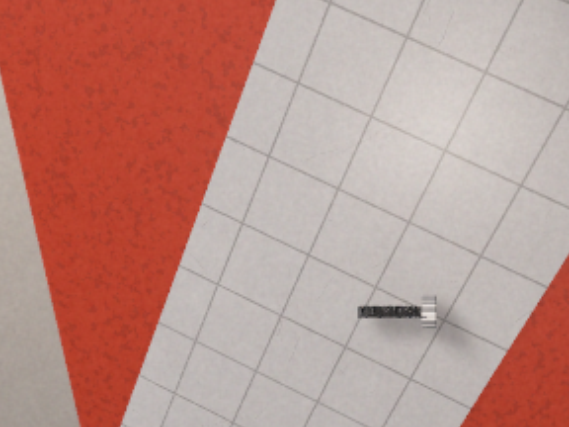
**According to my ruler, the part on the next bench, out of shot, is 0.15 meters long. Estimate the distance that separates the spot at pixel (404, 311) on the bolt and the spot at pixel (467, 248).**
About 0.051 meters, straight-line.

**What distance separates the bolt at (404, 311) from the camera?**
Somewhere near 0.386 meters.

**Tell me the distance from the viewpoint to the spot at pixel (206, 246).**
Looks like 0.42 meters.

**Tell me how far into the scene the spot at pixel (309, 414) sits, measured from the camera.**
It's about 0.432 meters away.

